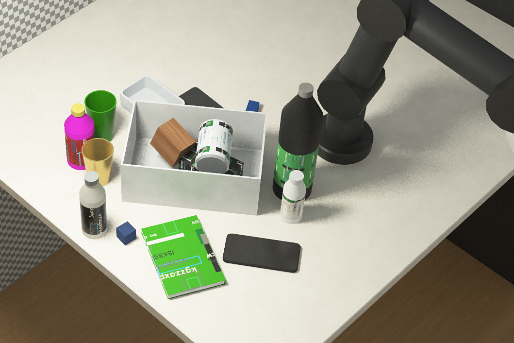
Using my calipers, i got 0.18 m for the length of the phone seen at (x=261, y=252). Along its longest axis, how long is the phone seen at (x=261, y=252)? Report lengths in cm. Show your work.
Real span: about 18.0 cm (from the question)
So the length is 18.0 cm.
